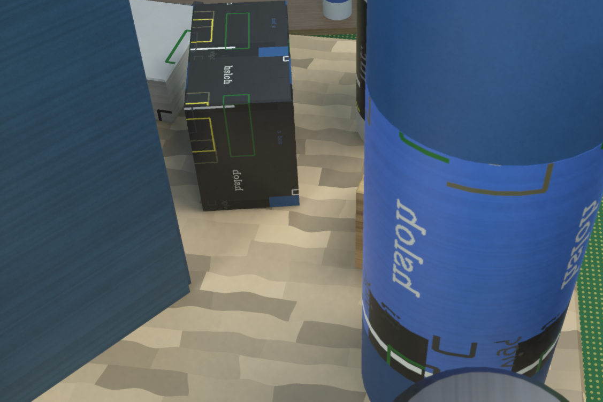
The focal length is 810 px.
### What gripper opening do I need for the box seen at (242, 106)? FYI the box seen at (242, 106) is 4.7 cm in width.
4.7 cm

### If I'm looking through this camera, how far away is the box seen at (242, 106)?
It's 35.4 cm away.

